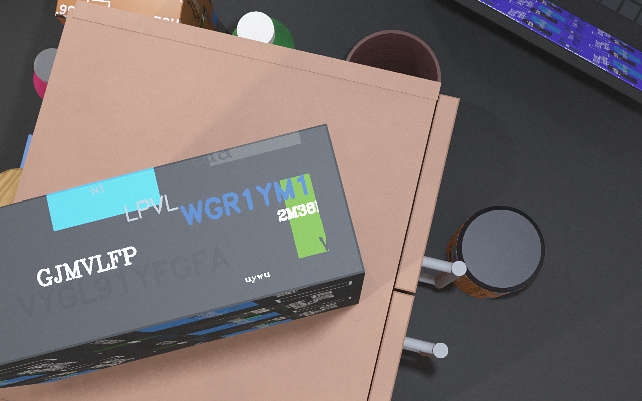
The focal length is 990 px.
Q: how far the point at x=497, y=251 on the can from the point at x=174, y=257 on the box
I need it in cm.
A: 50.6 centimetres
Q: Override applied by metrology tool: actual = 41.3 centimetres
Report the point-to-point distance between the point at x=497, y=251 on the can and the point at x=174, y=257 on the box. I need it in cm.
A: 41.3 centimetres
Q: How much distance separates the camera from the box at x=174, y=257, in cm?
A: 30 centimetres
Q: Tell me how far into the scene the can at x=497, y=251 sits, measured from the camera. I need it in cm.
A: 67.8 centimetres
